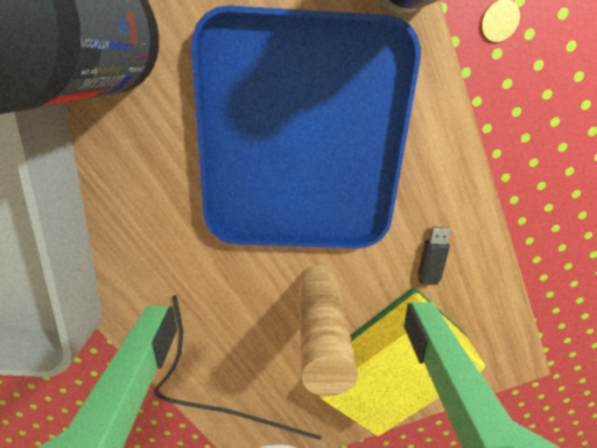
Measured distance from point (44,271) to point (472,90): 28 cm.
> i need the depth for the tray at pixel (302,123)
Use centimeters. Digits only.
21.3
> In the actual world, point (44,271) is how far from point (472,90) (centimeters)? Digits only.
28
